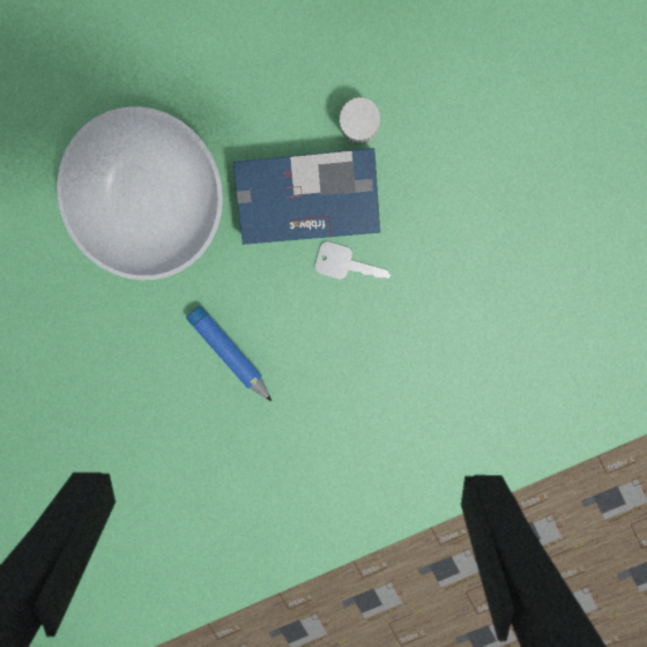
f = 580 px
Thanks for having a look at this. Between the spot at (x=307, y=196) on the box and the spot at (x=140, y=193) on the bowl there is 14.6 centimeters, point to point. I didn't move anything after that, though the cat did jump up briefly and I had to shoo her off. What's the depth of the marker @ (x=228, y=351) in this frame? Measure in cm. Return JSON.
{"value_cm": 48.5}
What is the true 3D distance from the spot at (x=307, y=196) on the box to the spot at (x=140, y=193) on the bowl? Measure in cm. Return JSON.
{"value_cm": 14.6}
